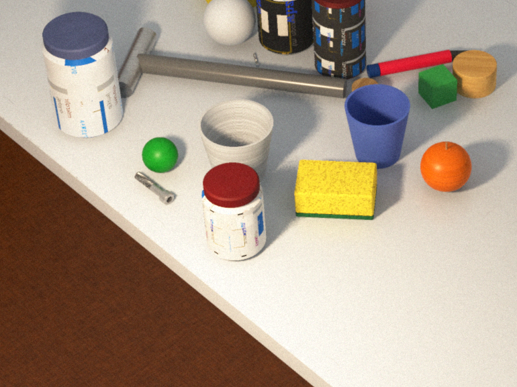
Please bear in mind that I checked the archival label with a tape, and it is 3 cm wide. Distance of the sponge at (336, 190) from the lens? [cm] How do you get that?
Actual span ≈ 9.3 cm
Edge pixels: (295, 188), (376, 191)
Apparent span = sqrt((376 - 295)^2 + (191 - 188)^2) = 81 px
Focal length ≈ 1740 px
Depth = focal length * actual span / apparent span = 1740 * 9.3 / 81 = 199.8 cm
